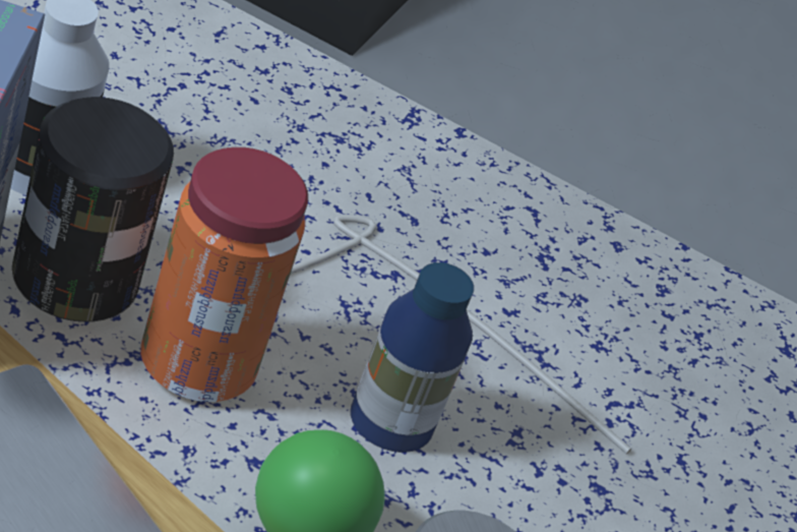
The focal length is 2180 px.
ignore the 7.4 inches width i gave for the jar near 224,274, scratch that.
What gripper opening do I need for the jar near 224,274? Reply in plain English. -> Looks like 2.6 inches.
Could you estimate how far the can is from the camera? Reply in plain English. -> Looks like 45.7 inches.
